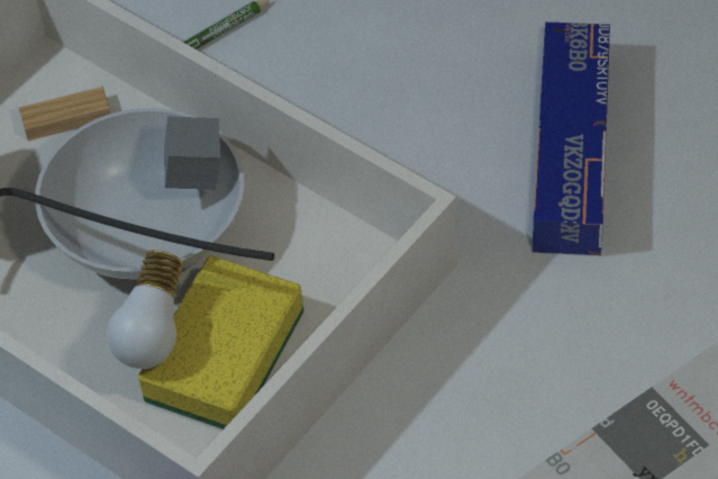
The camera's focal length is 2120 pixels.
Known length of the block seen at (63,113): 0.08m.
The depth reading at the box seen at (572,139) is 1.92m.
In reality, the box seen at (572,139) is 0.06m wide.
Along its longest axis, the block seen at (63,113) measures 0.08m.
